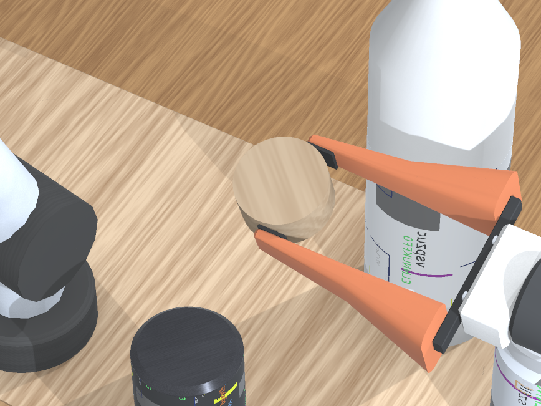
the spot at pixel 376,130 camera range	153cm
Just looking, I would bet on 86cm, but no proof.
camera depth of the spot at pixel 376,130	153cm
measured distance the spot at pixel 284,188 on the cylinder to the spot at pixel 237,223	37cm
